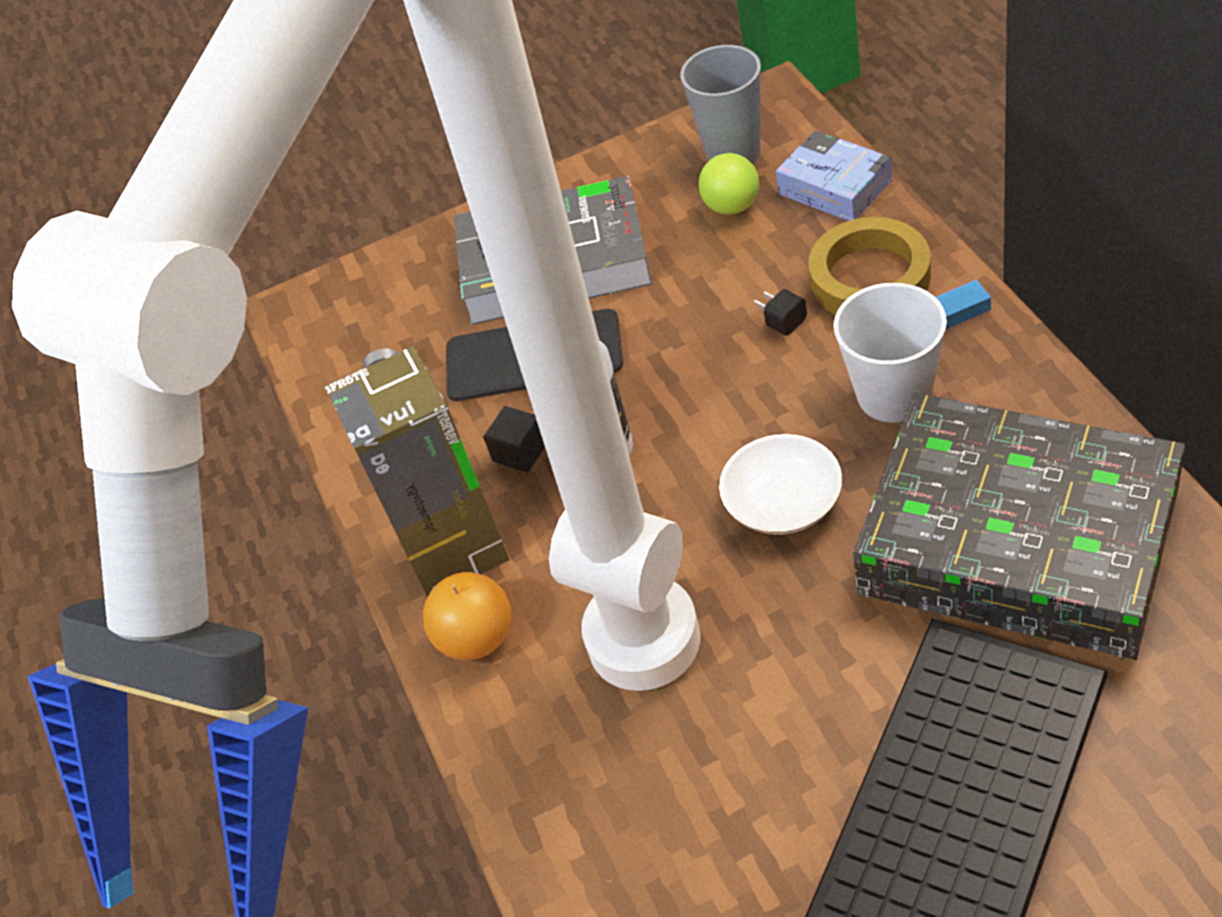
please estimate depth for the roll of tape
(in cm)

141.2 centimetres

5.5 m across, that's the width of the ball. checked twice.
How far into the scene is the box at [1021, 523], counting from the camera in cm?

113.4 centimetres

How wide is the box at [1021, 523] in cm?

20.9 centimetres

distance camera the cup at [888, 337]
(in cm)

130 centimetres

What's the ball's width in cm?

It looks closer to 5.5 centimetres, so I'd double-check that 5.5 m.

